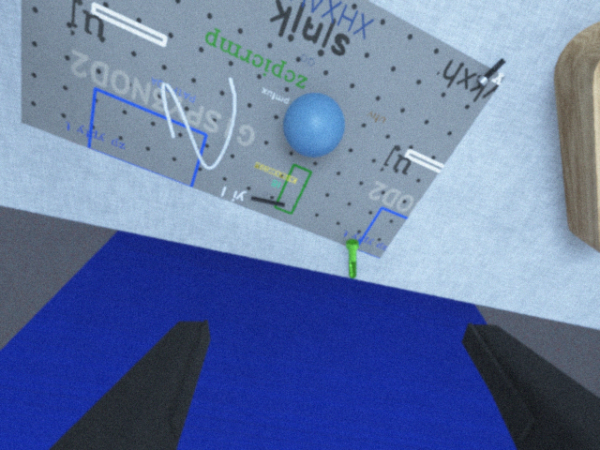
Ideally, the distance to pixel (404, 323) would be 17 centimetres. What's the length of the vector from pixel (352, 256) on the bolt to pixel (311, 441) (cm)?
Pixel (352, 256) on the bolt and pixel (311, 441) are 37.3 centimetres apart.

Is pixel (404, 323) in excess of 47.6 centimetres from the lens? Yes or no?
yes

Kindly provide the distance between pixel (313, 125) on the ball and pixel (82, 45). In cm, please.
The distance from pixel (313, 125) on the ball to pixel (82, 45) is 22.4 centimetres.

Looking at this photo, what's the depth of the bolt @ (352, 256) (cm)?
The depth of the bolt @ (352, 256) is 38.7 centimetres.

